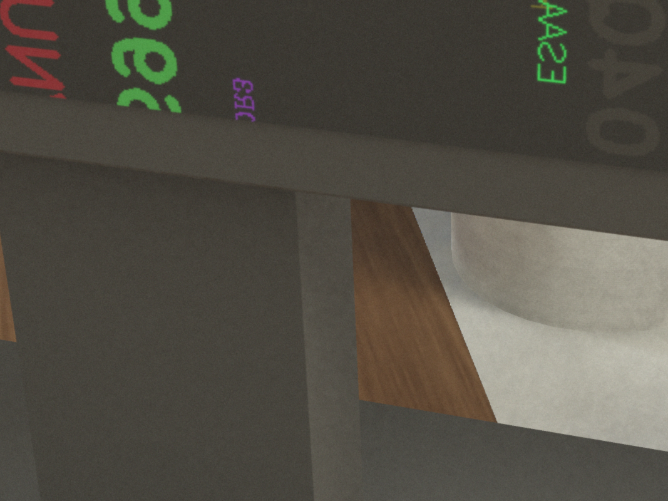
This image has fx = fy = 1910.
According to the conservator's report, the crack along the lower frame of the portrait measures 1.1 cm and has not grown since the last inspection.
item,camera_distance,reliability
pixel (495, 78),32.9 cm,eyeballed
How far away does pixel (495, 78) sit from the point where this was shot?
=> about 26.9 cm
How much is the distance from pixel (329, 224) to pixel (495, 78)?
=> about 6.1 cm
